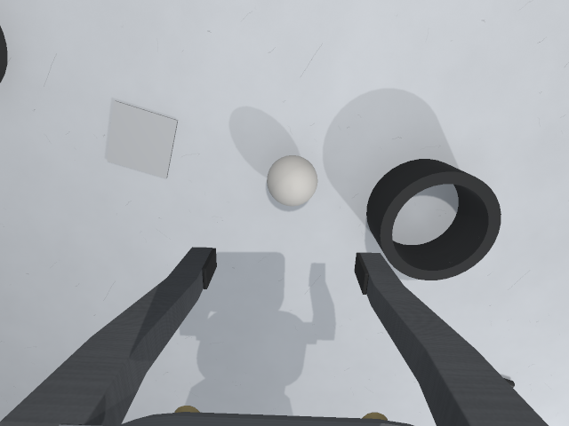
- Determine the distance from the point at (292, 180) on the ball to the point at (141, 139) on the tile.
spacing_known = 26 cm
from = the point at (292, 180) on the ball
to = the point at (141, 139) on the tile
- 26 cm
